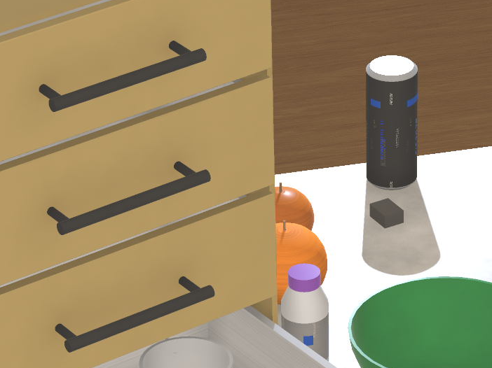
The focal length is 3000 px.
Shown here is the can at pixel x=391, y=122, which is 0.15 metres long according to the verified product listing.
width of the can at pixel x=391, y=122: 0.06 metres
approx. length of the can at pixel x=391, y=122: 0.15 metres
